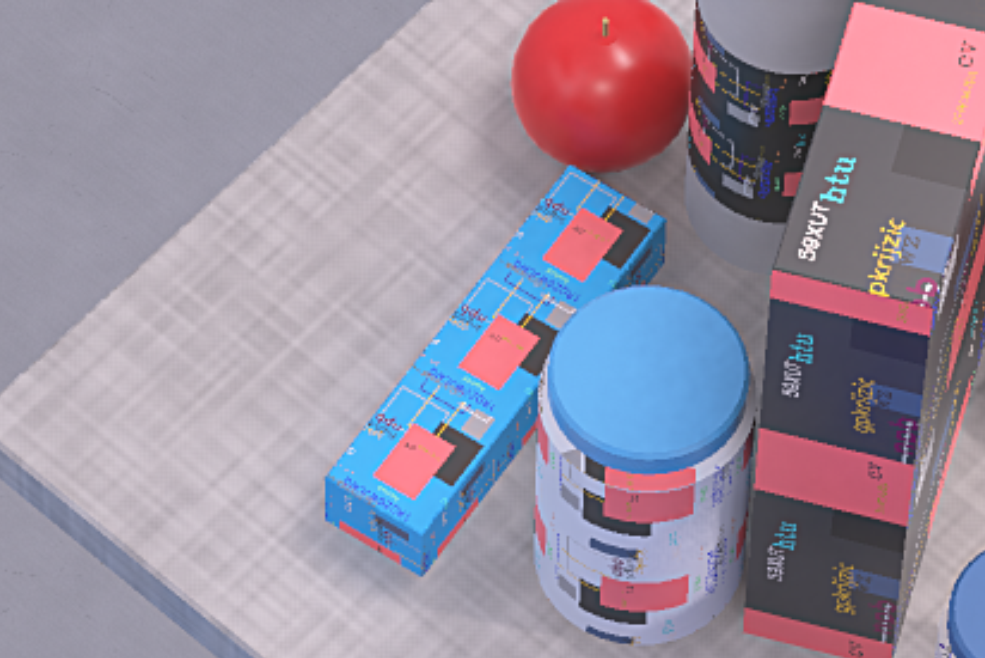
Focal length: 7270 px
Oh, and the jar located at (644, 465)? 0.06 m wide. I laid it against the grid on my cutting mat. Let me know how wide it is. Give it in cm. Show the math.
Real span = 6.0 cm (your figure)
There's nothing to calculate: the width is 6.0 cm.
